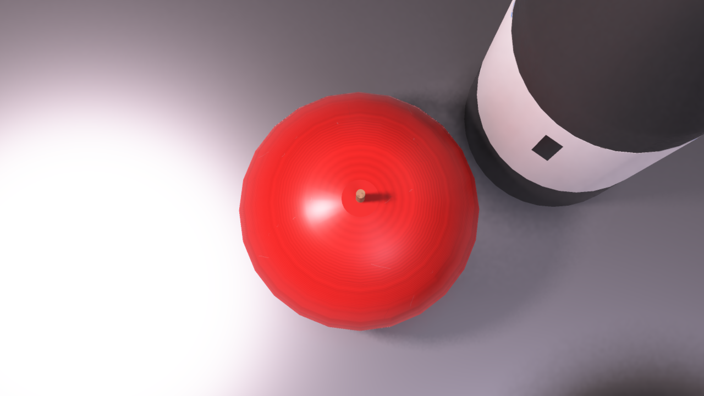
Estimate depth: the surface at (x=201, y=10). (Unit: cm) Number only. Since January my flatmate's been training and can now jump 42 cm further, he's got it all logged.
40.3
